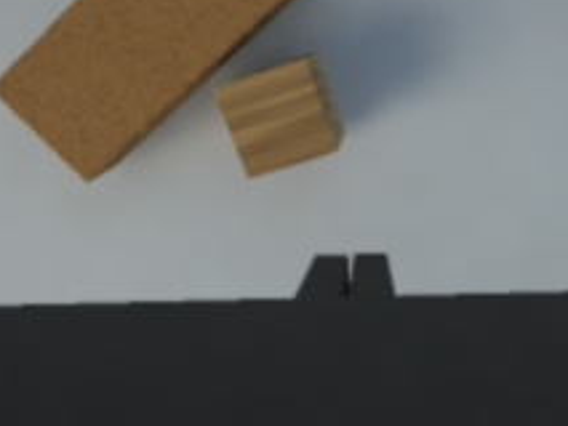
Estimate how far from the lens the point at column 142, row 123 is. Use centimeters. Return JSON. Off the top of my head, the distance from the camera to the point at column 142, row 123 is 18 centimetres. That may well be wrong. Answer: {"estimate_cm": 21.8}
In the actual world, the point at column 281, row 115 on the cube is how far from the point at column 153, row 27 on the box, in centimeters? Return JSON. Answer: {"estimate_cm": 4.6}
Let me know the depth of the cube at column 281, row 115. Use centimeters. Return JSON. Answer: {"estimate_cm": 20.4}
